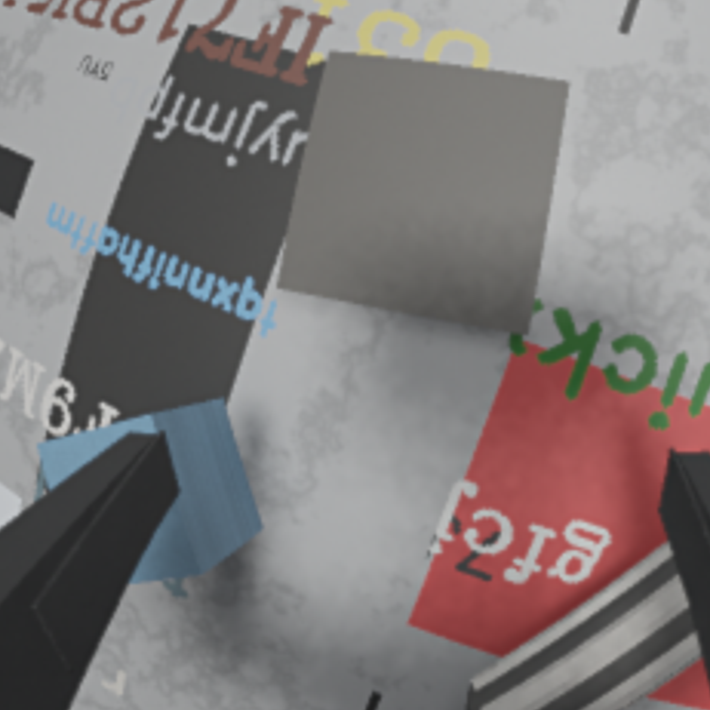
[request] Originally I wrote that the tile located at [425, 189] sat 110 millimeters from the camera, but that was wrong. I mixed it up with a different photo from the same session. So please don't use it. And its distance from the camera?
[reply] 123 millimeters
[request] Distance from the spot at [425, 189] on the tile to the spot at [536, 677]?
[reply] 95 millimeters
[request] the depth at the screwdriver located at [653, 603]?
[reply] 99 millimeters
